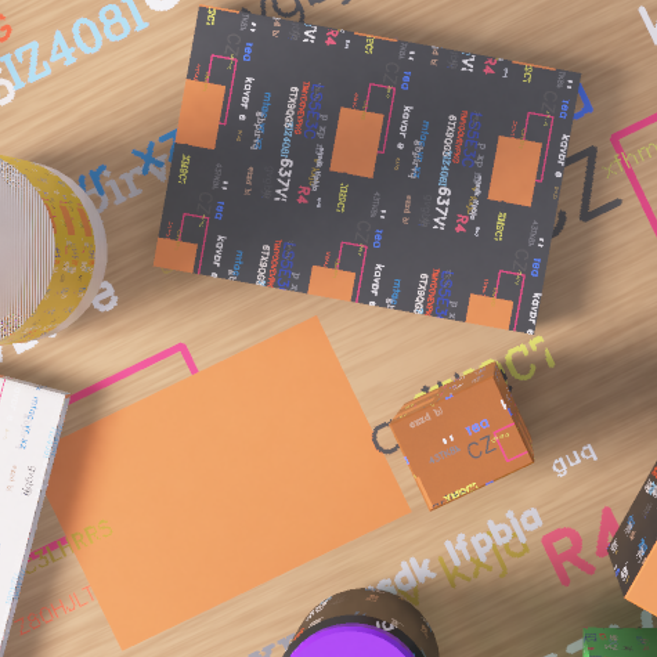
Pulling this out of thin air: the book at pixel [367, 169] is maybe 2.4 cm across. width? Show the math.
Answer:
Depth ≈ 131.6 cm
Endpoints: (343, 298), (390, 38)
Size in the image = √((390 − 343)² + (298 − 38)²) = 264 px
Focal length ≈ 2770 px
Actual size = depth × size in the image / focal length = 131.6 × 264 / 2770 = 12.5 cm
